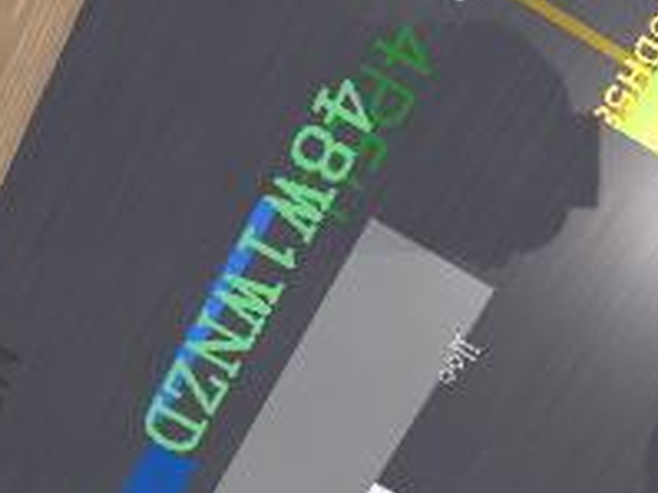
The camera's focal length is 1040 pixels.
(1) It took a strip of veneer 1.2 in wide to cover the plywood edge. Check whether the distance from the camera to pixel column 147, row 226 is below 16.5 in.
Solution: Yes
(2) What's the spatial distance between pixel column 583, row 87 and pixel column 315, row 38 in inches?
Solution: ~2.5 in
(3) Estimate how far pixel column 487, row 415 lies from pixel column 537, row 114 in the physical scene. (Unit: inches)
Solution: ~3 in
